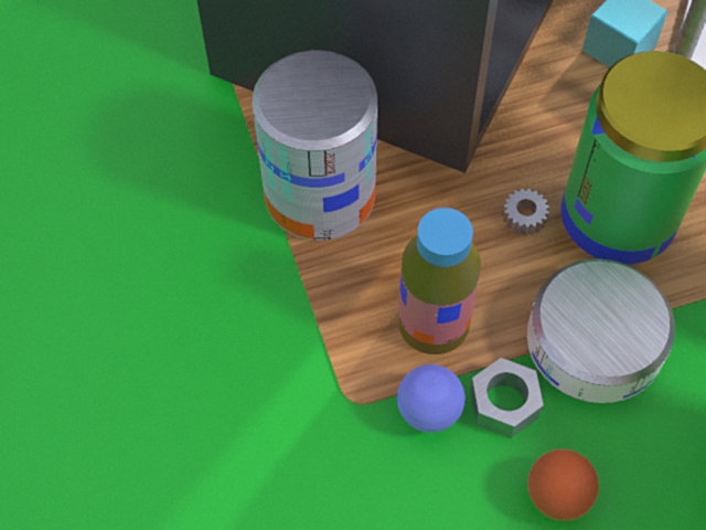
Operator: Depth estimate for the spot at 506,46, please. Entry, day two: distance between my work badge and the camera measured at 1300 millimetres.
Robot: Approximately 809 millimetres
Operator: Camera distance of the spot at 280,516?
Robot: Approximately 661 millimetres
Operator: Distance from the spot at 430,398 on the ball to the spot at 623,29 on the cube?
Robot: Approximately 308 millimetres
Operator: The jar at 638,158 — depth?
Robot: Approximately 643 millimetres
